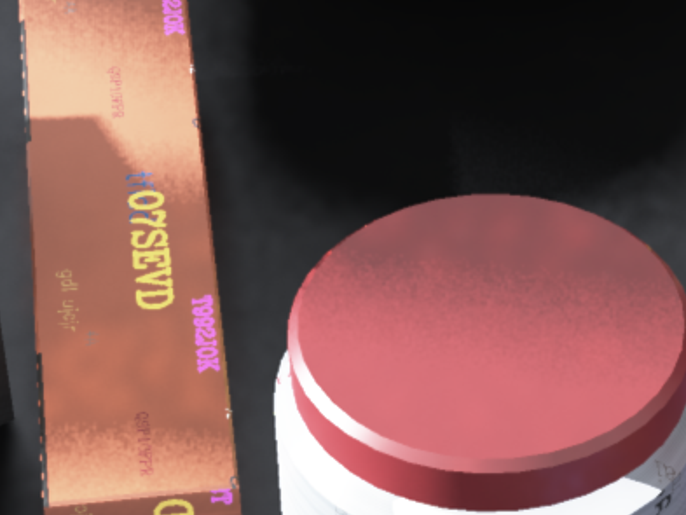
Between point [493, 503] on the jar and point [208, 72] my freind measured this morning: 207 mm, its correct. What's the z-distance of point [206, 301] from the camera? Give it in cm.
57.2

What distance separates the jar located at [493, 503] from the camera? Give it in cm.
47.2

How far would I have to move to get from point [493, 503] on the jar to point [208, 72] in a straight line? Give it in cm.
20.7

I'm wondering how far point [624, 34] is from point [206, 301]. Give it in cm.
13.3

